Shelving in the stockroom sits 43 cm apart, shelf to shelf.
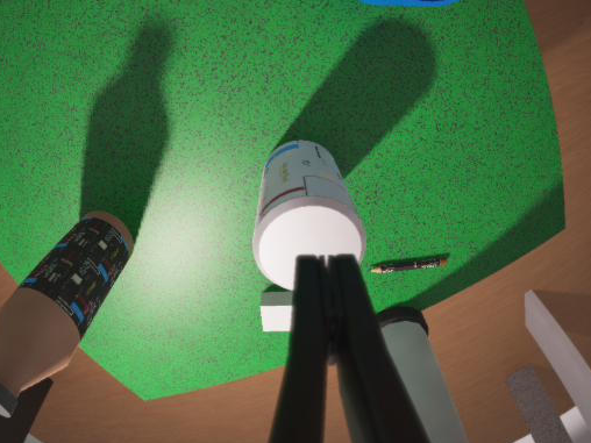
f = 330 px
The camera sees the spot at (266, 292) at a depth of 35.8 cm.
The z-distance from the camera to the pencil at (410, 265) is 33.9 cm.
